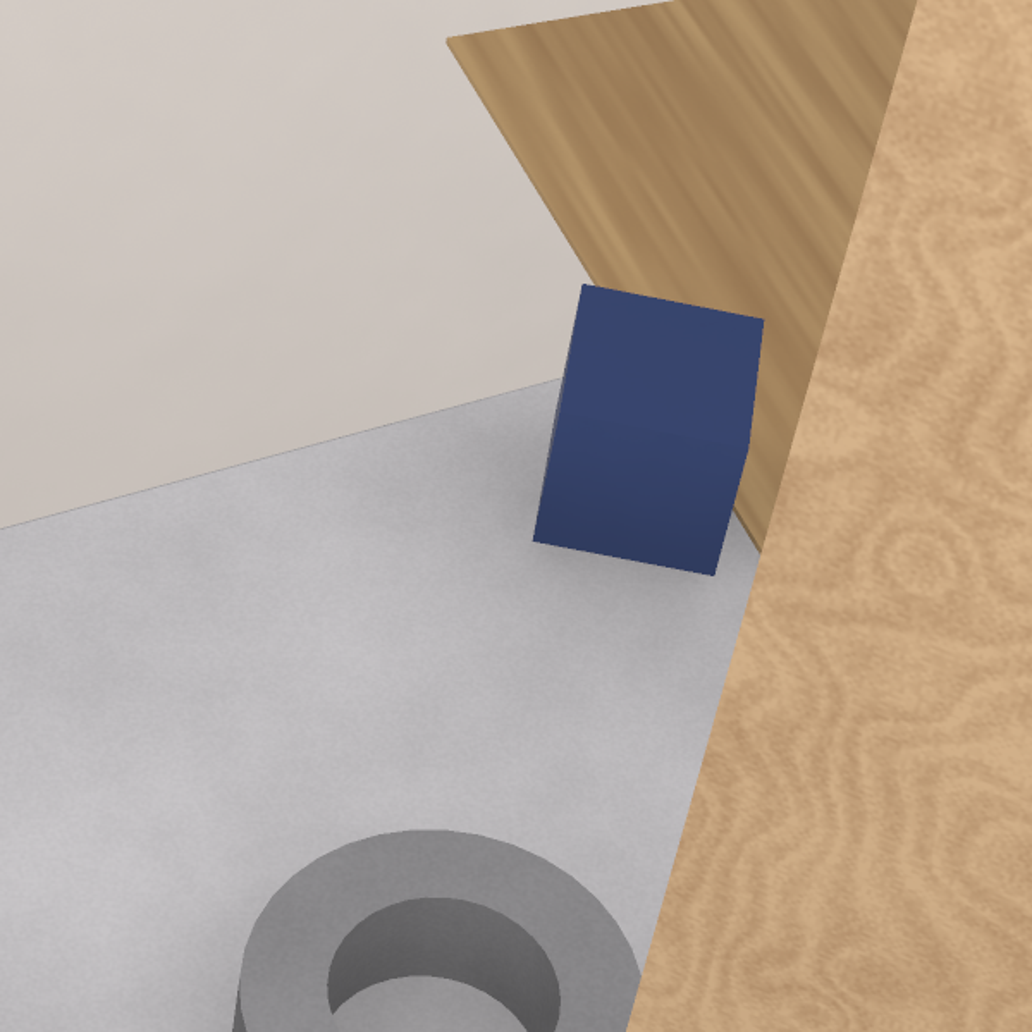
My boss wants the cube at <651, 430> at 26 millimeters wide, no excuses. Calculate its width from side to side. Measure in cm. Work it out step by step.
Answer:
Depth: about 52.6 cm
Edge pixels: (555, 412), (748, 449)
Size in pixels = sqrt((748 - 555)^2 + (449 - 412)^2) = 197 px
Focal length: about 3390 px
Real size = depth * size in pixels / focal length = 52.6 * 197 / 3390 = 3.1 cm
